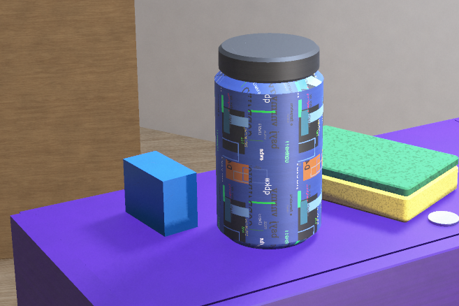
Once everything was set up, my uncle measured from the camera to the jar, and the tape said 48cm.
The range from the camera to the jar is 48cm.
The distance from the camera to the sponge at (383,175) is 54cm.
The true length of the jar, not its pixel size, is 10cm.
